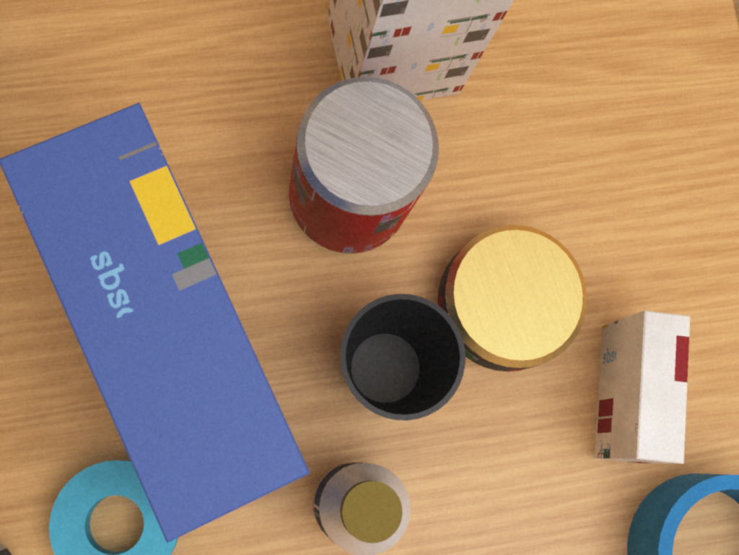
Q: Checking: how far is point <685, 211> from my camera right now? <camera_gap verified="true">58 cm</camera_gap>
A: 58 cm
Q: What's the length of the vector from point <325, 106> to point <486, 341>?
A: Around 14.6 cm
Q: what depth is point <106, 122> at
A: Around 37.7 cm
